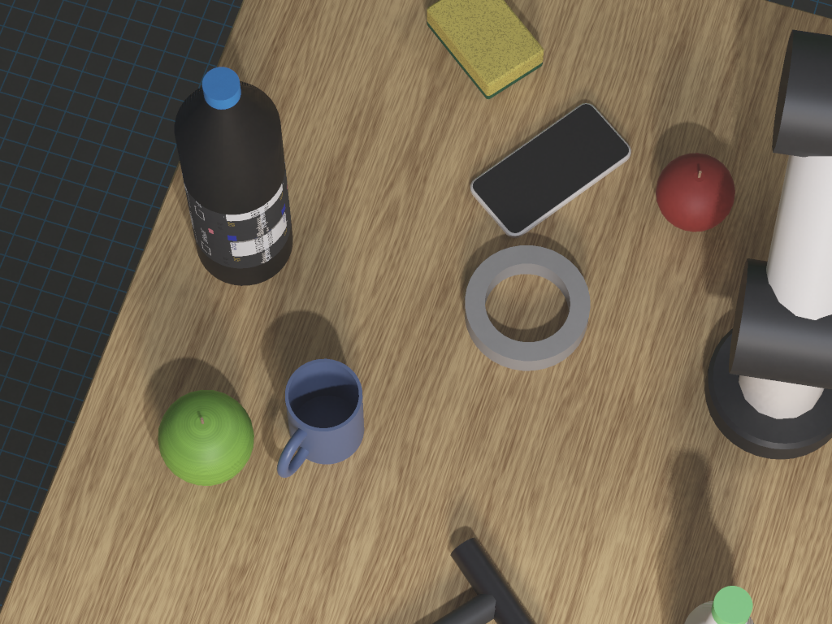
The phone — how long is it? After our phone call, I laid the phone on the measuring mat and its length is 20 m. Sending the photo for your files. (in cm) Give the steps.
20 m can't be right, so I'll go by the picture.
Depth ≈ 236.7 cm
Endpoints: (489, 213), (611, 126)
Apparent size = sqrt((611 - 489)^2 + (213 - 126)^2) = 150 px
Focal length ≈ 2590 px
Actual size = depth * apparent size / focal length = 236.7 * 150 / 2590 = 13.7 cm
